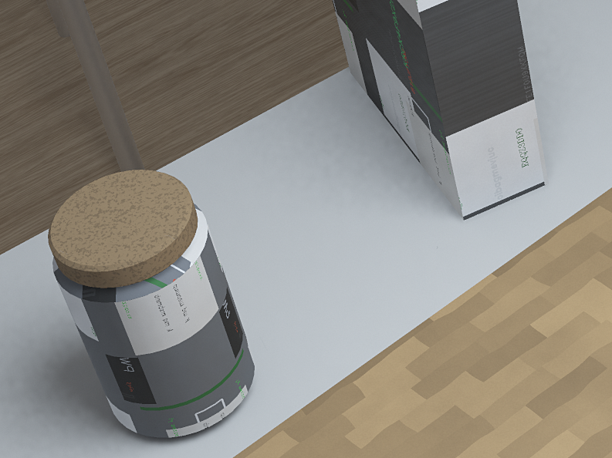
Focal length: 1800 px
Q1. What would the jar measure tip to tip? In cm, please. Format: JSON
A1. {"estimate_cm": 14.2}

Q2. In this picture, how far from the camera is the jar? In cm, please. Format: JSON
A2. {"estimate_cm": 88.6}

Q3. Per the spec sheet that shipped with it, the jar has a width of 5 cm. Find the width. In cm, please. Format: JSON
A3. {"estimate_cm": 5}

